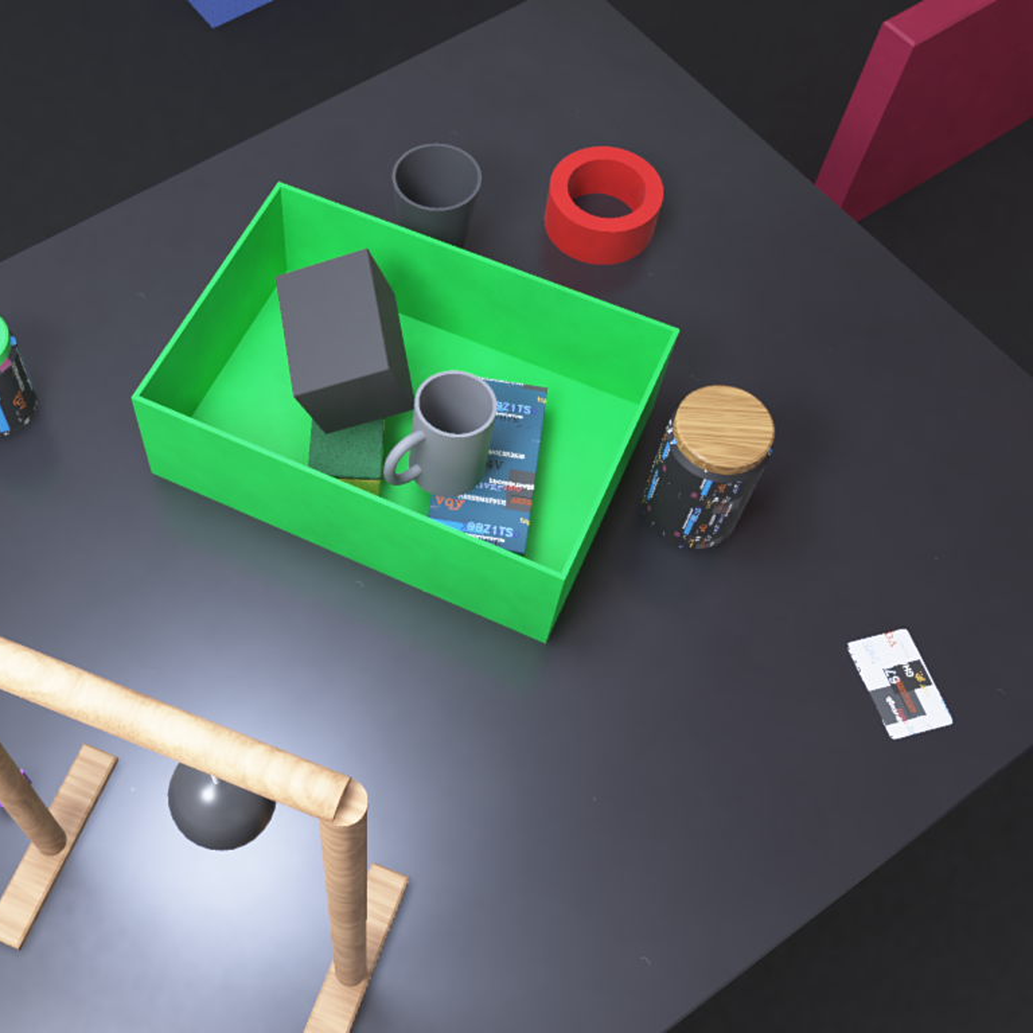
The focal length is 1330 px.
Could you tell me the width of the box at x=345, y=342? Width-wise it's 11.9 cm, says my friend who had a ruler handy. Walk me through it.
True size = 11.9 cm (as stated)
No estimate is needed, so the answer is 11.9 cm.
